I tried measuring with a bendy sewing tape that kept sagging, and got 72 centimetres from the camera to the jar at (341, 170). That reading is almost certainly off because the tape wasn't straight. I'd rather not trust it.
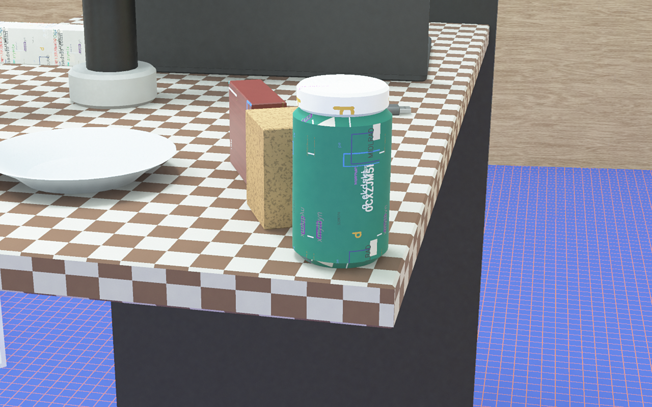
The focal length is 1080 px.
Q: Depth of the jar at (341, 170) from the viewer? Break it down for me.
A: Real size ≈ 12.6 cm
Endpoints: (342, 75), (342, 268)
Size in the image = 268 − 75 = 193 px
Depth = focal length × real size / size in the image = 1080 × 12.6 / 193 = 70.5 cm
